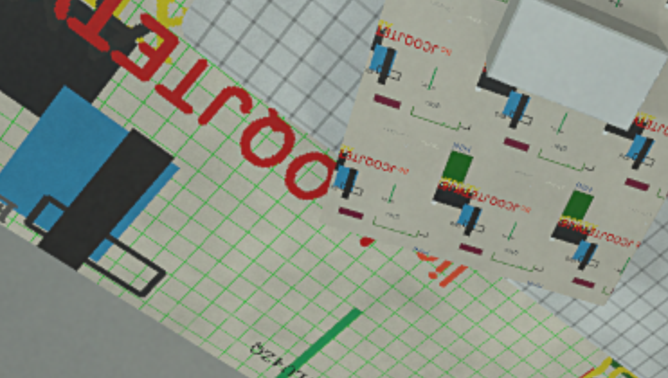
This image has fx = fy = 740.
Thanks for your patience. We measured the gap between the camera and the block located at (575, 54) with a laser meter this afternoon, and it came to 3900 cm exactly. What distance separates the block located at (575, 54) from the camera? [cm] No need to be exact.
About 24 cm, going by the photo. Is 3900 cm a typo?
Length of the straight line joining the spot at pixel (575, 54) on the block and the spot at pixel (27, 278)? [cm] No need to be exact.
150 cm
